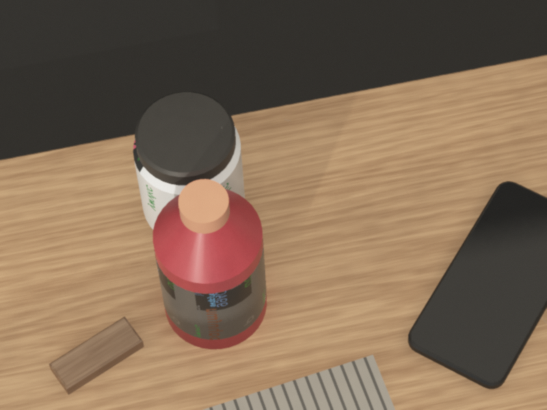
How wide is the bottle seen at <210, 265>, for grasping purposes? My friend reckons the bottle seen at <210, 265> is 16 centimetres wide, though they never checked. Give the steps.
Depth: about 109.8 cm
Edge pixels: (158, 272), (263, 255)
Span in pixels = sqrt((263 - 158)^2 + (272 - 255)^2) = 106 px
Focal length: about 1790 px
True span = depth * span in pixels / focal length = 109.8 * 106 / 1790 = 6.5 cm
